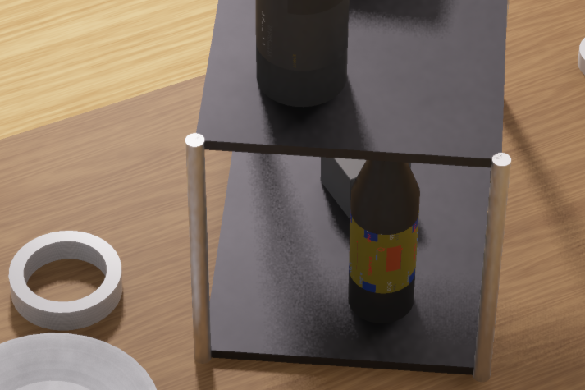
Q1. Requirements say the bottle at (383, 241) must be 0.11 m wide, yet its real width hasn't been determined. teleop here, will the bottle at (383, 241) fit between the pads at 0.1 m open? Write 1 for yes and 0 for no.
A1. 1

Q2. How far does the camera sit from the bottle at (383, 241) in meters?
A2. Approximately 2.06 m.

